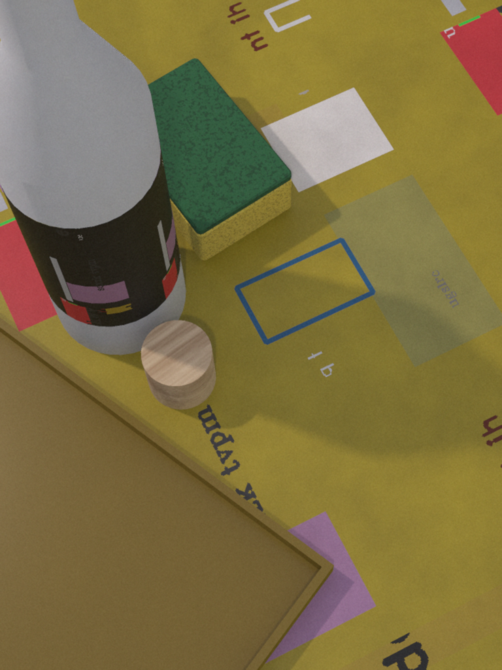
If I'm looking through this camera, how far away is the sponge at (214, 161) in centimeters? 66.2 centimeters
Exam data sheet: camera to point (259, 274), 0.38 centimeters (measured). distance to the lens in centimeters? I think there's been a mix-up: it looks like 67.7 centimeters, not 0.38 centimeters.
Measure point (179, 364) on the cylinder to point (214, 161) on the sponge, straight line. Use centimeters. 12.5 centimeters
